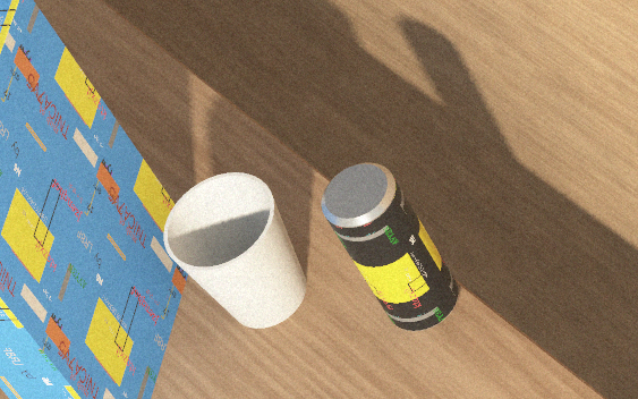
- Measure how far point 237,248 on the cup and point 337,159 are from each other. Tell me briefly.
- Somewhere around 0.71 metres.
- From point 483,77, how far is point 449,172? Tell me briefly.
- Approximately 0.32 metres.
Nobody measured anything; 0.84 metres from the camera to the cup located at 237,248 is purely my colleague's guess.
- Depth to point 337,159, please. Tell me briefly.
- About 2.82 metres.
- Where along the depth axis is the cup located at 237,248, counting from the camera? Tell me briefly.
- The camera is 2.12 metres from the cup located at 237,248.
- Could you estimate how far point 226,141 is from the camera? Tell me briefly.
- 2.23 metres.
